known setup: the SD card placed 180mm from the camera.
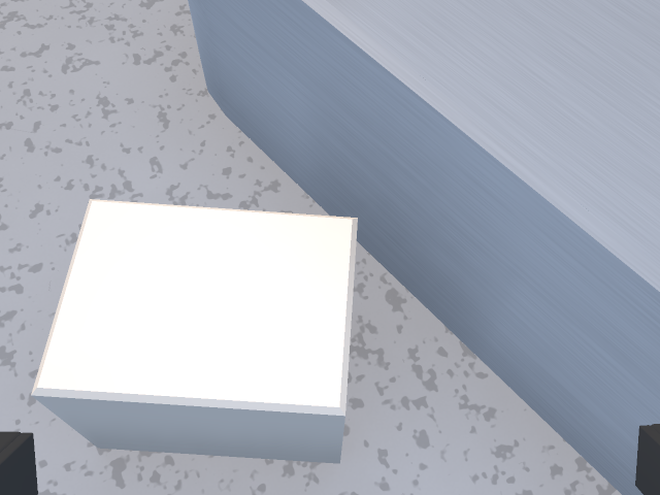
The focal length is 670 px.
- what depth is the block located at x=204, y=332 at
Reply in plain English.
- The scene depth at the block located at x=204, y=332 is 147mm.
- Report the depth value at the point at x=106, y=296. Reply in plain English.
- The point at x=106, y=296 is at a depth of 151mm.
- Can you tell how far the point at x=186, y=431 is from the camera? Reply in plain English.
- Along the camera's viewing axis, the point at x=186, y=431 is 161mm out.
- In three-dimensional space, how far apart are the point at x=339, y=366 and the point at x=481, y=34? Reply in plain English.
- Straight-line distance, the point at x=339, y=366 to the point at x=481, y=34: 168mm.
